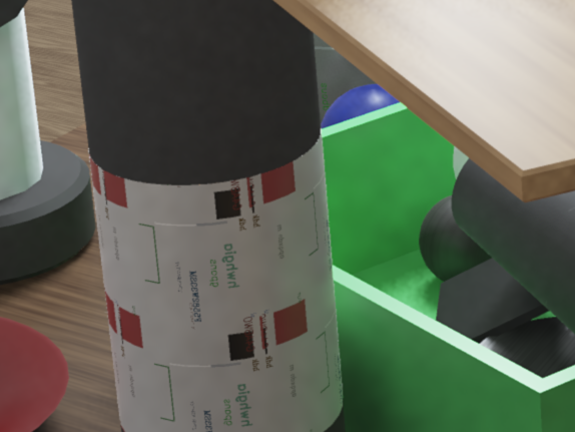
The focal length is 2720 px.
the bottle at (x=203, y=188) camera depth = 98.6 centimetres
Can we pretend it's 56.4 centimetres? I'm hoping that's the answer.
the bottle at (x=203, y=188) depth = 98.6 centimetres
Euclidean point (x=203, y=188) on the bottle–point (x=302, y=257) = 5.2 centimetres
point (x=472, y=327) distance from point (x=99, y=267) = 23.9 centimetres
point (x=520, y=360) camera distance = 109.4 centimetres
